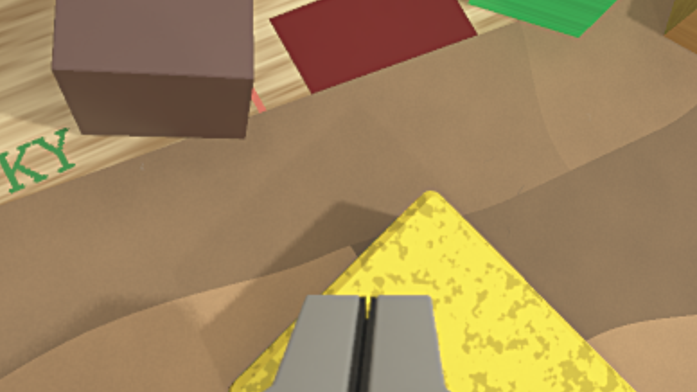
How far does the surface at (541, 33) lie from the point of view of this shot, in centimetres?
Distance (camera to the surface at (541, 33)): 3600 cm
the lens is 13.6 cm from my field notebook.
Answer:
I think there's been a mix-up: it looks like 23 cm, not 3600 cm.
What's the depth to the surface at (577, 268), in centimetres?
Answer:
Roughly 21.1 cm.
